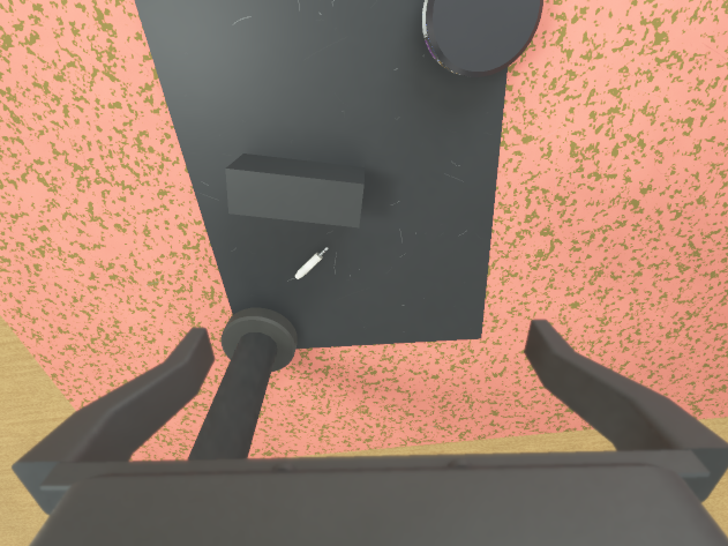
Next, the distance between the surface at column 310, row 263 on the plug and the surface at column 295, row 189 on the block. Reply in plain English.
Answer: 107 mm
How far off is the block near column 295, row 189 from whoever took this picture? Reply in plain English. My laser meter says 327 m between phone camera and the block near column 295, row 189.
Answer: That 327 m doesn't fit this picture. I'd estimate 327 mm.
